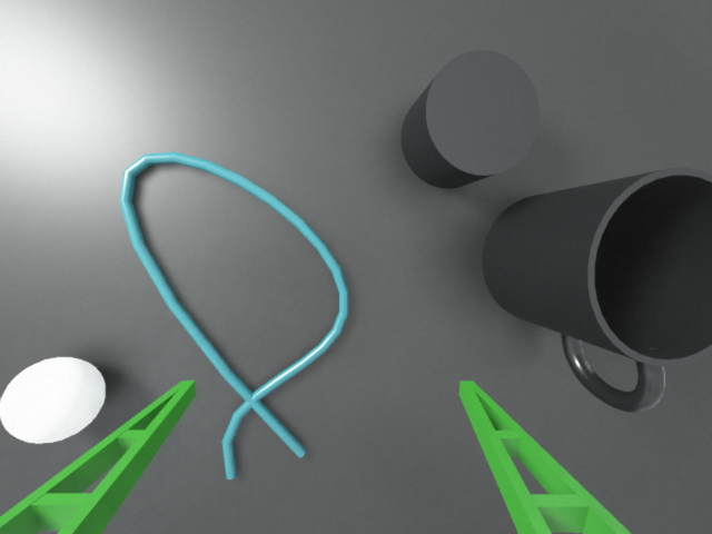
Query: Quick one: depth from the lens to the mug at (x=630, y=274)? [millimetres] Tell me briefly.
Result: I'd estimate 208 mm.
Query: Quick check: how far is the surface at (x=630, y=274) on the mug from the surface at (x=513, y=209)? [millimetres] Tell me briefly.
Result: Around 78 mm.
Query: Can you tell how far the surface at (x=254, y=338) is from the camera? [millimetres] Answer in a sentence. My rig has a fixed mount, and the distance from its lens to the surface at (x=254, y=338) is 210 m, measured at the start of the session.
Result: It looks closer to 206 mm, so I'd double-check that 210 m.
